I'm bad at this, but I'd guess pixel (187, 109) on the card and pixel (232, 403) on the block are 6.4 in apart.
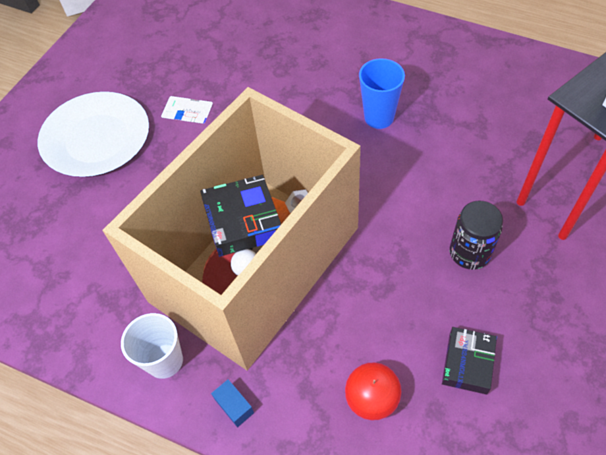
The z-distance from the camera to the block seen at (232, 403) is 35.2 in.
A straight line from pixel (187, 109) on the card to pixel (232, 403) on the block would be 23.2 in long.
